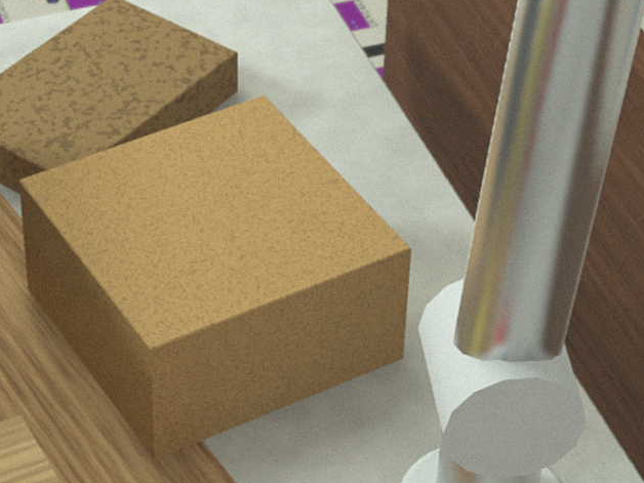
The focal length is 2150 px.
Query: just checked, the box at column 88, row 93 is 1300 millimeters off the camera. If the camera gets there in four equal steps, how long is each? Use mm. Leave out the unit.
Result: 325
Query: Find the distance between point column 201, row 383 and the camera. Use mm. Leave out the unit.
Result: 1099
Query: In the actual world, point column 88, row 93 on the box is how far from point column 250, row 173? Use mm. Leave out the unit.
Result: 175
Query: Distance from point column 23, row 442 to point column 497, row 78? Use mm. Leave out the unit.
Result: 452
